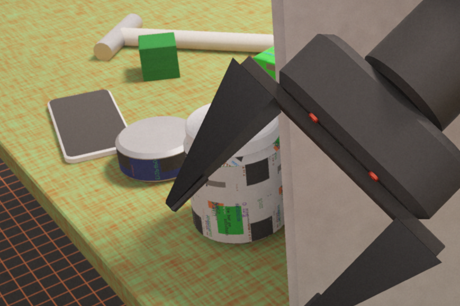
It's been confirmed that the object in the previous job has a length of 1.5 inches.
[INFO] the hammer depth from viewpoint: 40.5 inches
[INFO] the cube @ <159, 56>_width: 1.8 inches
